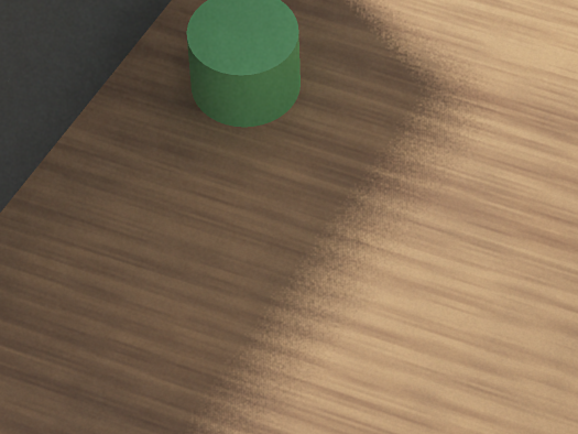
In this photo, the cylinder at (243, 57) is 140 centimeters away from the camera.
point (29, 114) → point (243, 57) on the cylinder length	11.4 centimeters
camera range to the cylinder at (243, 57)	140 centimeters
